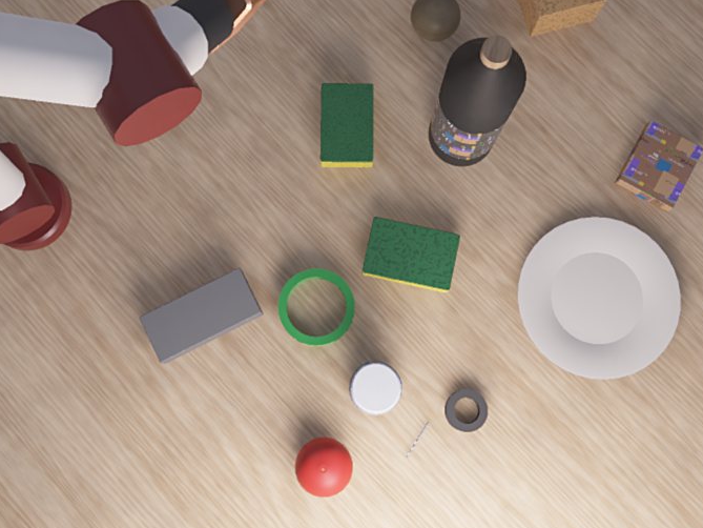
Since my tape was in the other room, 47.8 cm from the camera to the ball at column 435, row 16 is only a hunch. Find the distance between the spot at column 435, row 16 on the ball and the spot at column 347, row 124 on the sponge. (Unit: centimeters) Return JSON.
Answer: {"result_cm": 18}
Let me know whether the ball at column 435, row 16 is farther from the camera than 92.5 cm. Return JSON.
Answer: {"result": true}
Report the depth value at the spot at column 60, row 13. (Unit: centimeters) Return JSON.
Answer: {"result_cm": 128}
